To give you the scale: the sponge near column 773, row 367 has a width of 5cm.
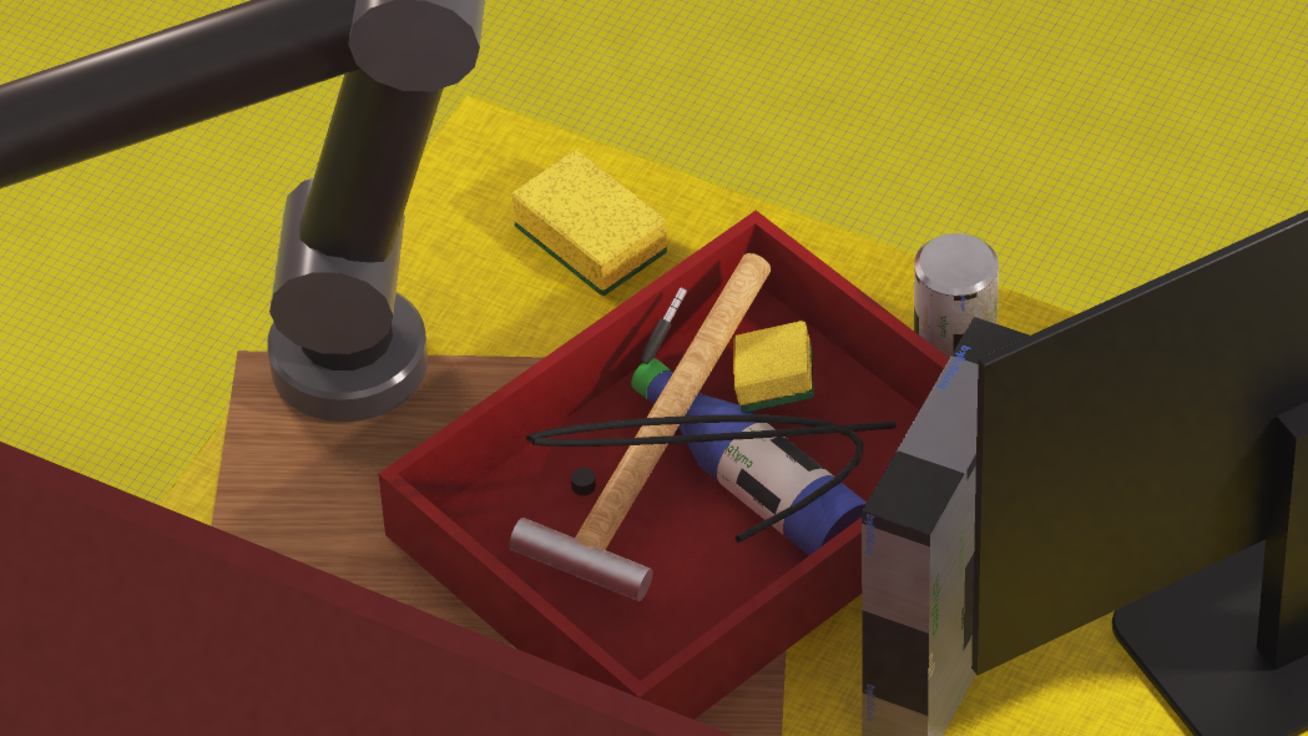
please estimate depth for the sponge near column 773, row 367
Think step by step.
Actual size = 5.0 cm, as given
Endpoints: (734, 375), (812, 358)
Size in the image = sqrt((812 - 734)^2 + (375 - 358)^2) = 80 px
Focal length ≈ 5070 px
Depth = focal length * actual size / size in the image = 5070 * 5.0 / 80 = 316.9 cm
